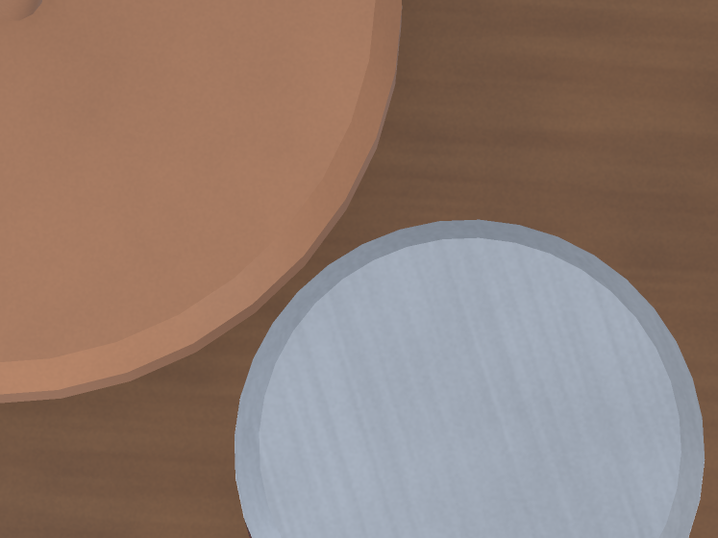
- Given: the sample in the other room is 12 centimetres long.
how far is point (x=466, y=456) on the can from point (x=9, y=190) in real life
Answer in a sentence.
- I'd say 14.1 centimetres.
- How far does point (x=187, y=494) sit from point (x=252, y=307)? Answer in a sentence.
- It comes to 3.7 centimetres.
